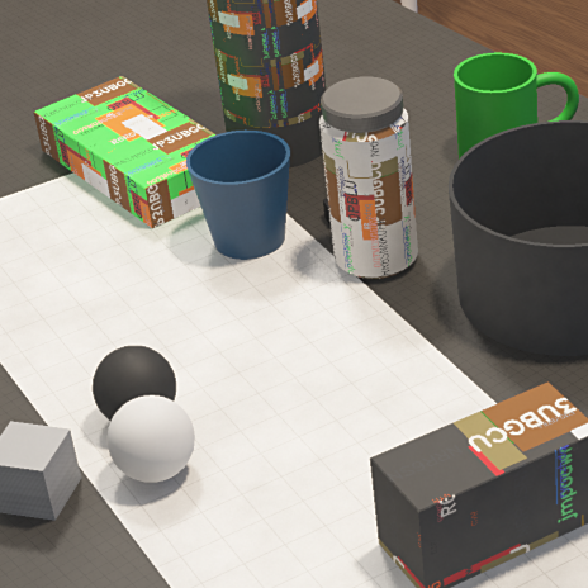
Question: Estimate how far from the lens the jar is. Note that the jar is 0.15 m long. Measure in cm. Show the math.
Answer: Real size: about 15.0 cm, as given
Opposite edges: (359, 78), (379, 277)
Apparent size = sqrt((379 - 359)^2 + (277 - 78)^2) = 200 px
Focal length: about 1790 px
Distance = focal length * real size / apparent size = 1790 * 15.0 / 200 = 134.2 cm
